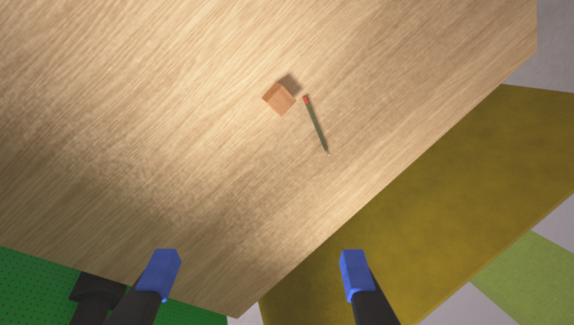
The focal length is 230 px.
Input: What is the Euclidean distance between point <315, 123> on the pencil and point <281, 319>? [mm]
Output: 607
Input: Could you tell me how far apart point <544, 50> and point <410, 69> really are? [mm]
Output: 2333
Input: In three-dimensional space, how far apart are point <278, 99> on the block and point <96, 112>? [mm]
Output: 257
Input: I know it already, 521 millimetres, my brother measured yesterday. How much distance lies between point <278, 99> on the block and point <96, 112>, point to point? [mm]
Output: 521
